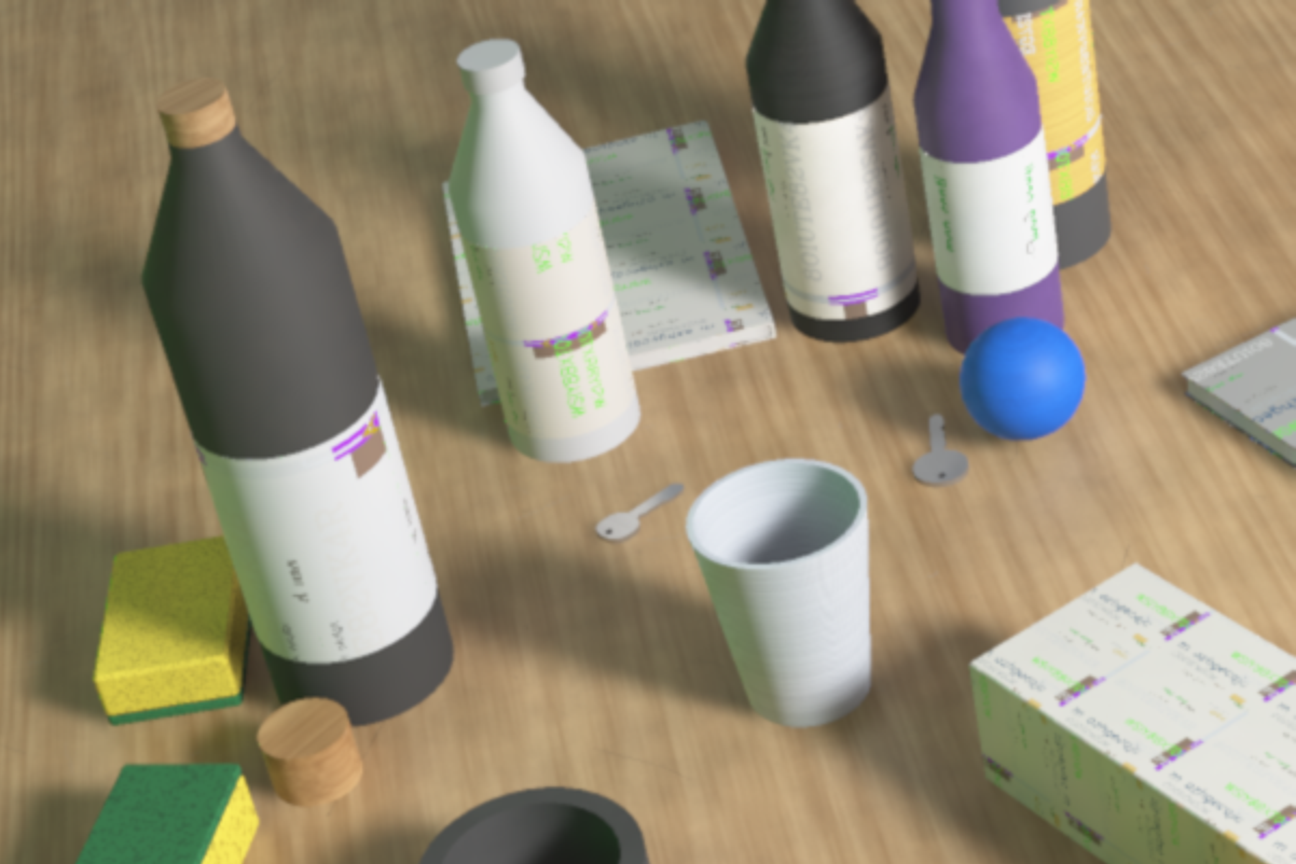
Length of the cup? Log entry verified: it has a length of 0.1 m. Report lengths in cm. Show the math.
Real size = 10.0 cm (as stated)
So the length is 10.0 cm.
